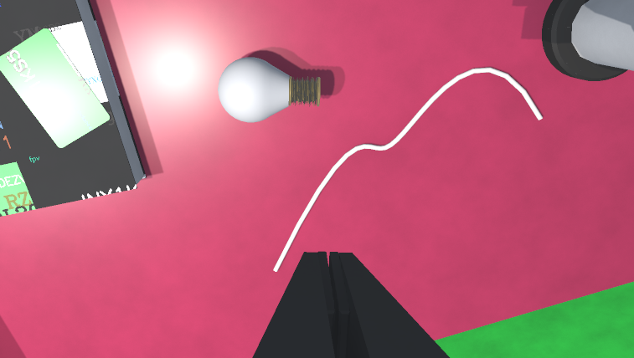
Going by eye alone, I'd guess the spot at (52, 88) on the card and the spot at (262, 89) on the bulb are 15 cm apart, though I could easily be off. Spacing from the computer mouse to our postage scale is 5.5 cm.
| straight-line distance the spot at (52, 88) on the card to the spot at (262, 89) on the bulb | 17.6 cm |
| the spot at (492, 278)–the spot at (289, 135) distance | 25.7 cm |
